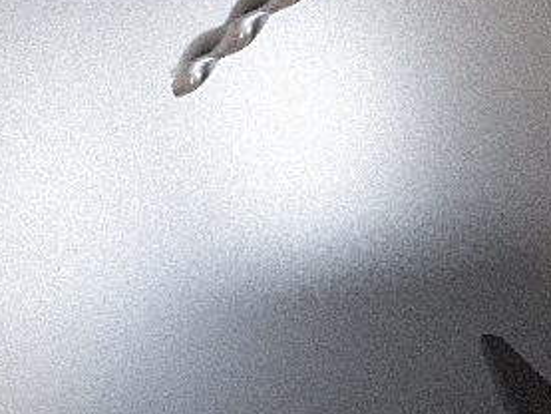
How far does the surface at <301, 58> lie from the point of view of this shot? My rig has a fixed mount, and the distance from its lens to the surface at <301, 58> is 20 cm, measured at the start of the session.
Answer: The depth of the surface at <301, 58> is 20 cm.
